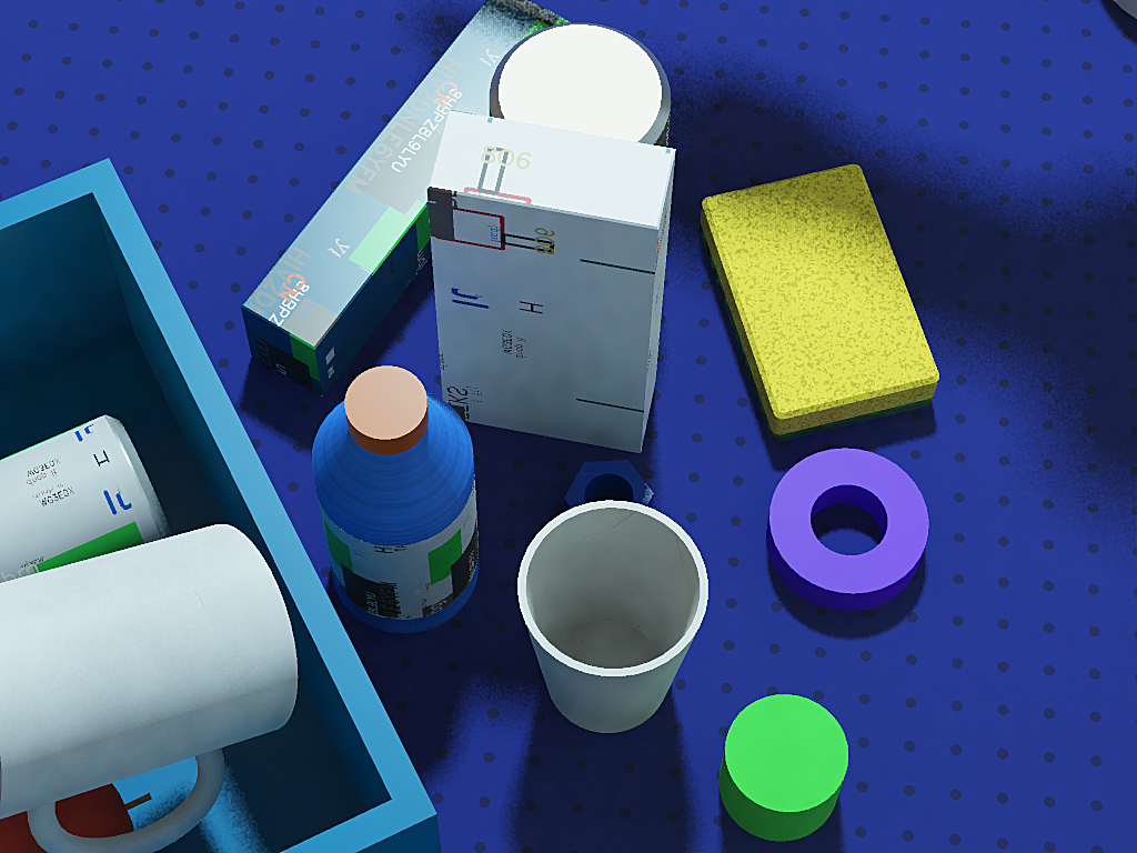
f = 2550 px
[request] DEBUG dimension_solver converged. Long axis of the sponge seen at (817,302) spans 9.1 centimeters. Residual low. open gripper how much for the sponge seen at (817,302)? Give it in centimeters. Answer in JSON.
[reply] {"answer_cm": 6}
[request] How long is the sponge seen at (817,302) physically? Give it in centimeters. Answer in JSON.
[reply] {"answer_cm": 9.1}
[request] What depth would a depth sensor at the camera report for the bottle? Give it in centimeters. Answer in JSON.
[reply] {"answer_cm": 75.5}
